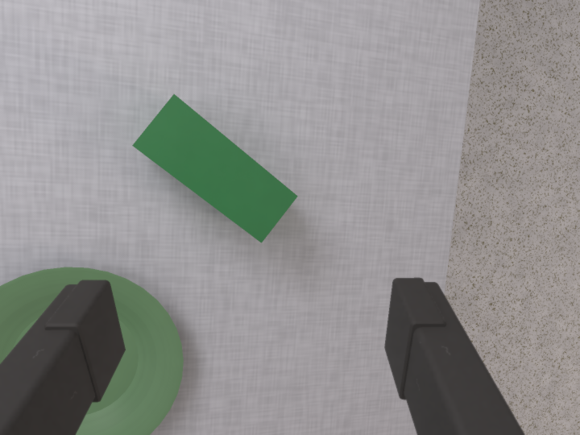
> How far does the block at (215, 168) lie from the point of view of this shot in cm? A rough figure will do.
28 cm
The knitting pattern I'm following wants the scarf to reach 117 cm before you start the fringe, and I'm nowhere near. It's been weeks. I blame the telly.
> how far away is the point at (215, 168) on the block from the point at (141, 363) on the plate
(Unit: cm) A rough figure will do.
18 cm
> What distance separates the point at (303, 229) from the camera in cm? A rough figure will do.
37 cm
